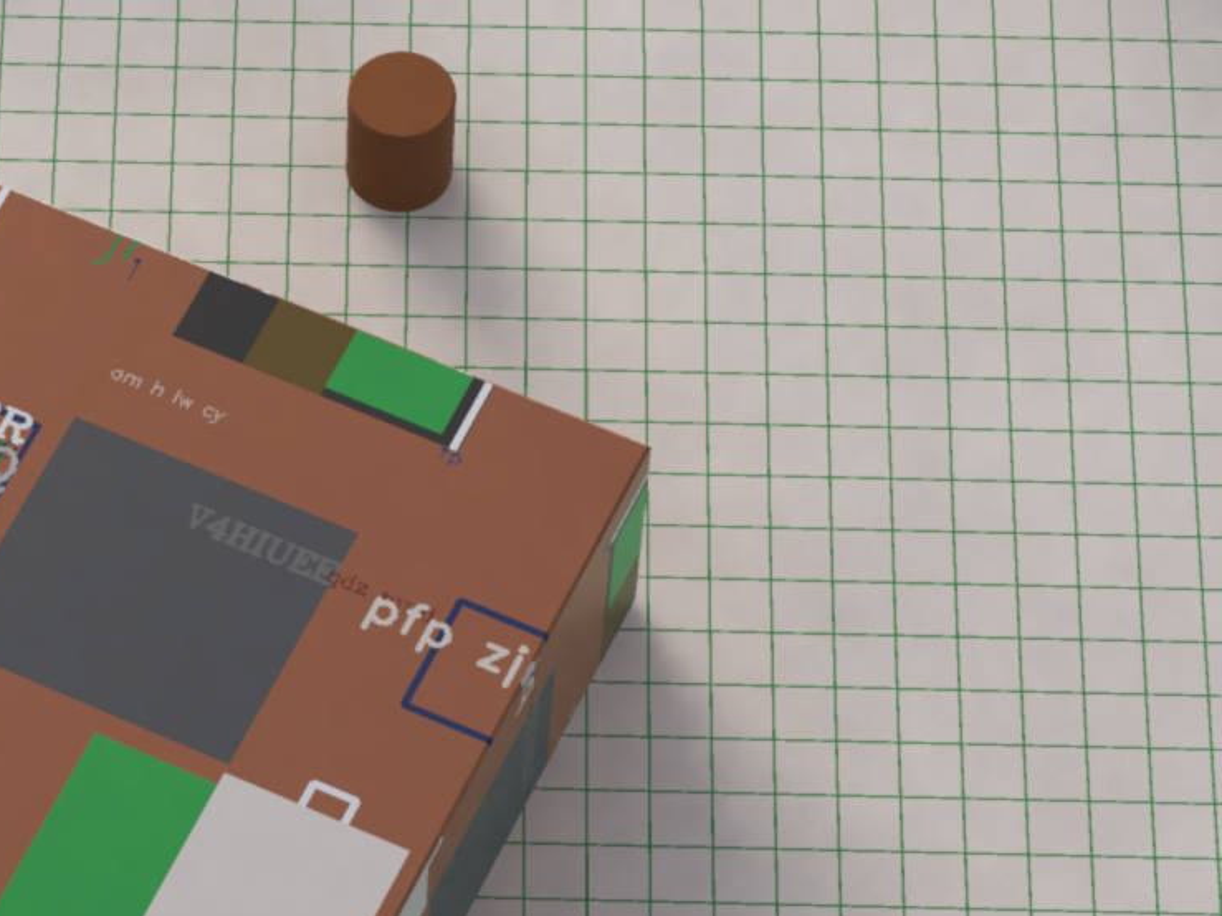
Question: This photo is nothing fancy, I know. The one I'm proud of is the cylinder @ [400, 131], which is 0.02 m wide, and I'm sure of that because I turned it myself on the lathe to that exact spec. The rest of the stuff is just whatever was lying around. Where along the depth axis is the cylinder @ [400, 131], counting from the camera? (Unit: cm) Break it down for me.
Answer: Actual span: about 2.0 cm (from the question)
Opposite edges: (348, 130), (454, 133)
Apparent span = sqrt((454 - 348)^2 + (133 - 130)^2) = 106 px
Focal length: about 6200 px
Distance = focal length * actual span / apparent span = 6200 * 2.0 / 106 = 117.0 cm
